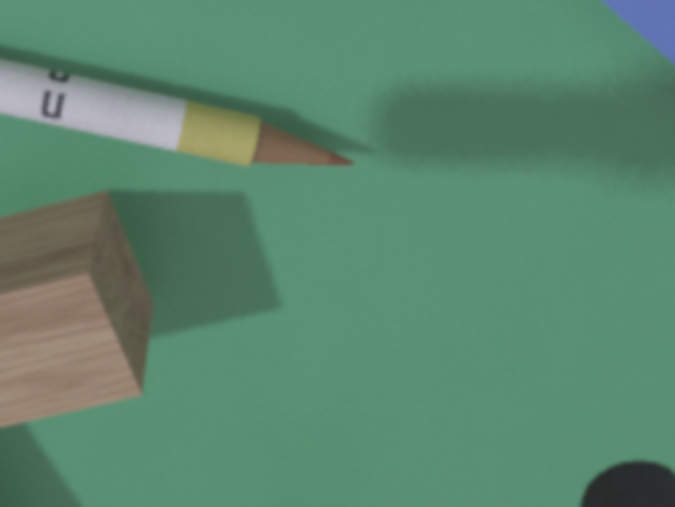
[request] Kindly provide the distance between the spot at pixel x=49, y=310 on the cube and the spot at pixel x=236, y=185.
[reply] 4.9 cm
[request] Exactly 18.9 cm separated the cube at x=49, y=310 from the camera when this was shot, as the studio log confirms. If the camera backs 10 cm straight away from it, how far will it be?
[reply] 28.9 cm
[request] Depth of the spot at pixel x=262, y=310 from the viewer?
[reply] 22.9 cm
